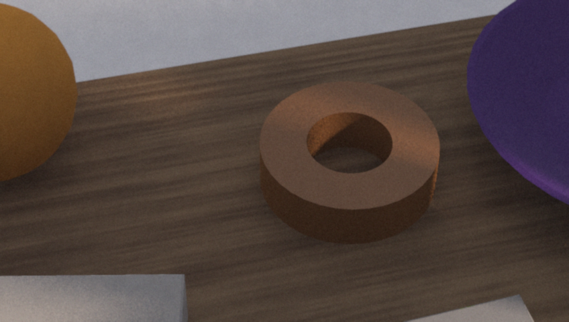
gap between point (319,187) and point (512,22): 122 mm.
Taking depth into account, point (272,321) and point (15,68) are 125 mm apart.
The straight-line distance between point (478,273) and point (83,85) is 180 mm.
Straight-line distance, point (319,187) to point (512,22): 122 mm.
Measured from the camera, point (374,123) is 461 mm away.
